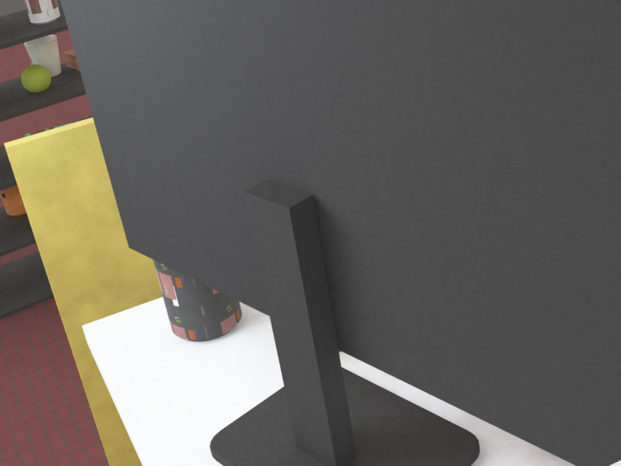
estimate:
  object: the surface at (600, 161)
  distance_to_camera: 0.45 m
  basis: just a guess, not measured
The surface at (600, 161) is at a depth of 0.55 m.
